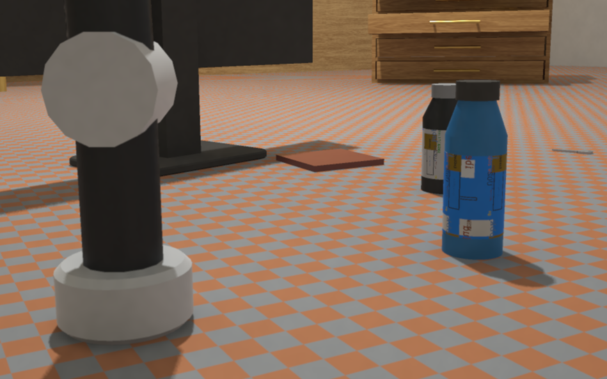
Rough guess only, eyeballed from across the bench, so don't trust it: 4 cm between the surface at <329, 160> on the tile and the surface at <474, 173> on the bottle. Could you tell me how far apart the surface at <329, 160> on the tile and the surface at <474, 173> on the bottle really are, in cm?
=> 40 cm
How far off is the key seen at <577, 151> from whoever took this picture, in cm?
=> 96 cm
